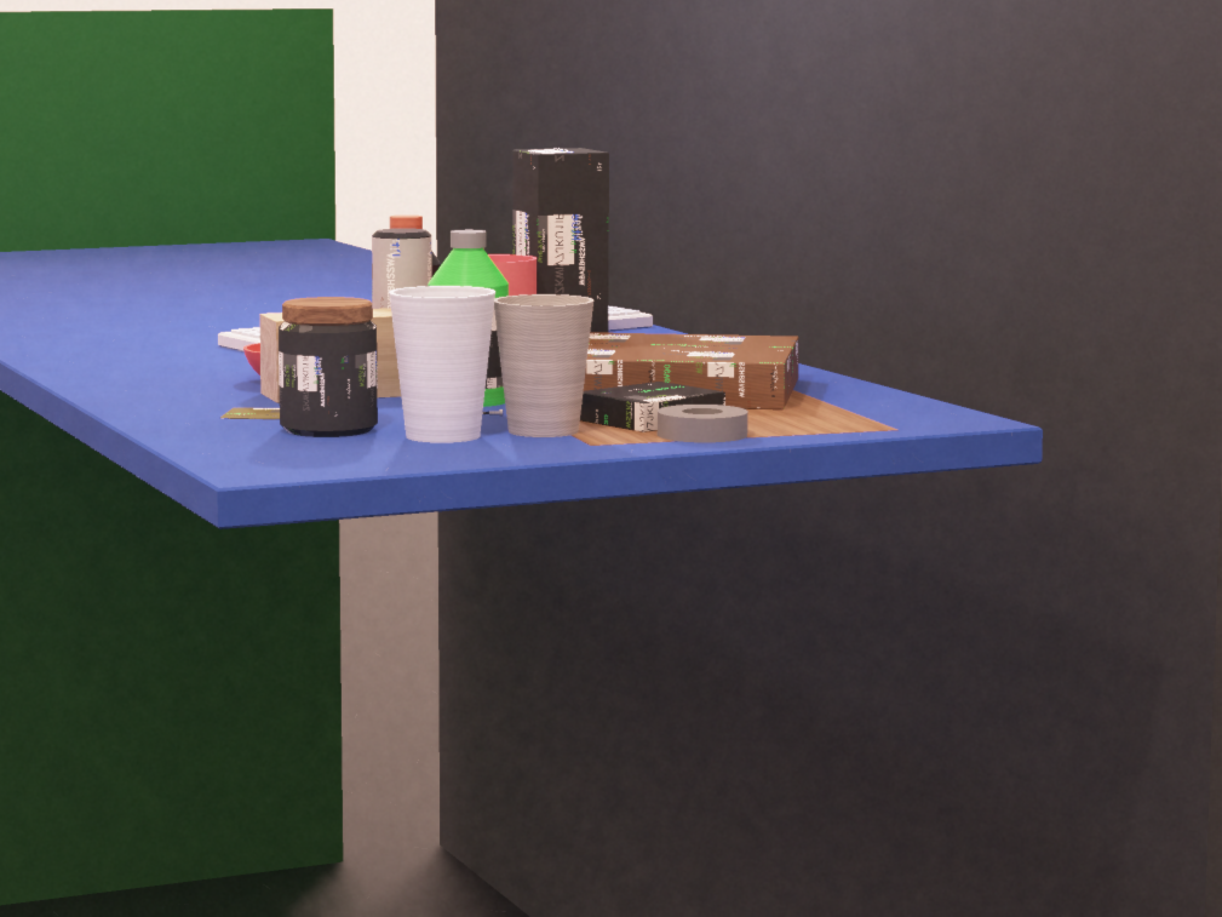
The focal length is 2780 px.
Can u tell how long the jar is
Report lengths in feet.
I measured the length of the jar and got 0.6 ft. 0.6
